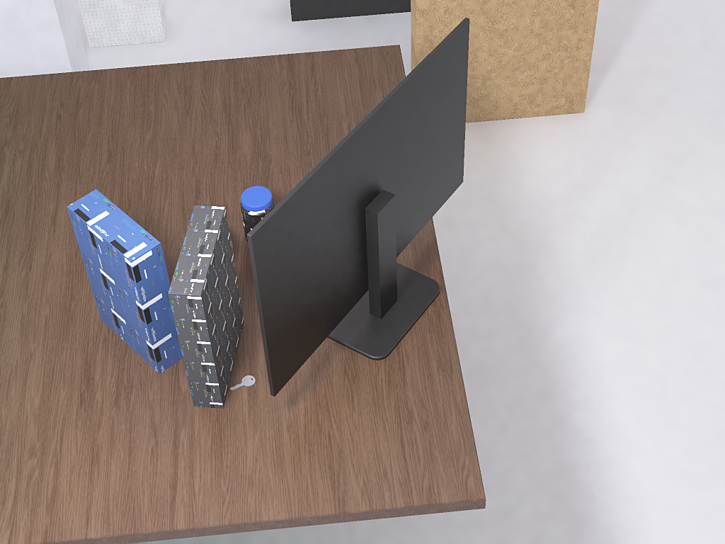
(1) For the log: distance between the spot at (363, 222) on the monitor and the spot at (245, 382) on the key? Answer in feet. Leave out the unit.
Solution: 1.2
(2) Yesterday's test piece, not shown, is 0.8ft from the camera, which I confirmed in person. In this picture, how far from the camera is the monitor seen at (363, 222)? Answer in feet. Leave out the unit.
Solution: 6.6
